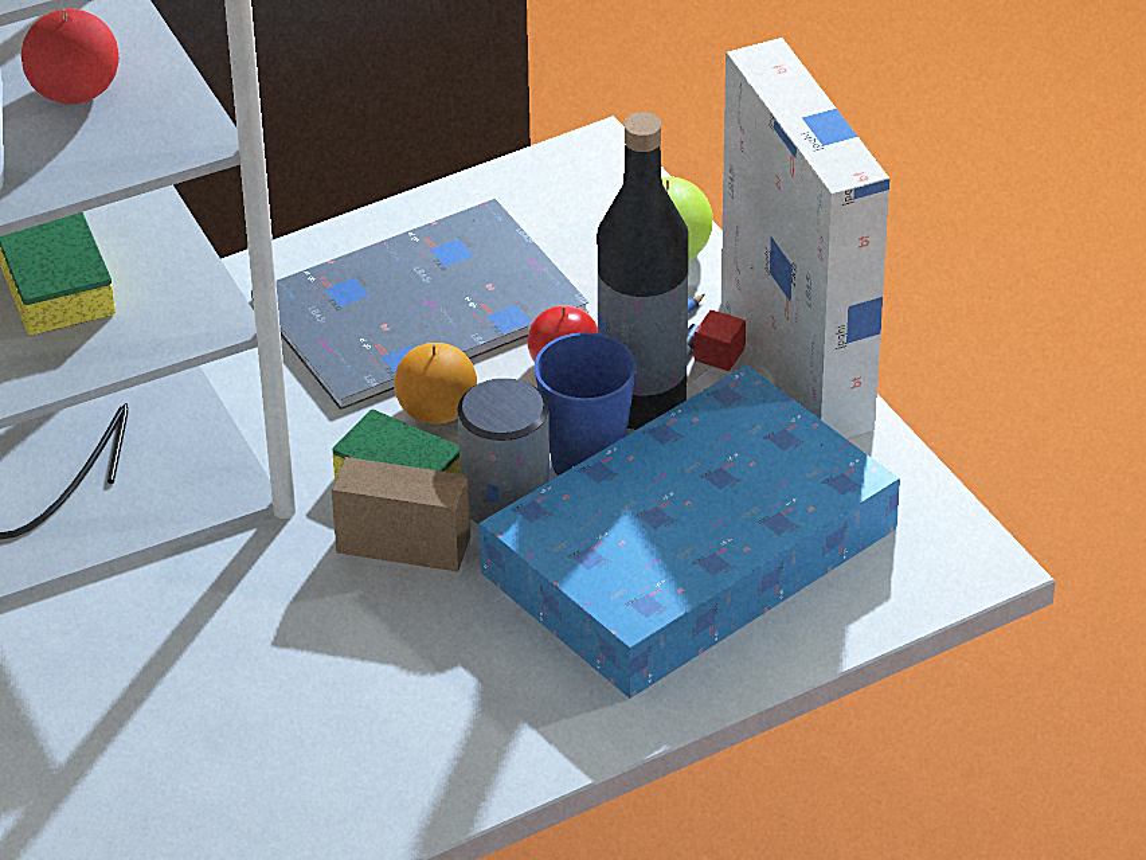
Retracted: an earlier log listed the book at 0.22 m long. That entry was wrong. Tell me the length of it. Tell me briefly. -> The longest visible dimension of the book is 0.25 m.
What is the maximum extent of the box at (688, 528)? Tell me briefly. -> The span of the box at (688, 528) along its longest direction is 0.3 m.
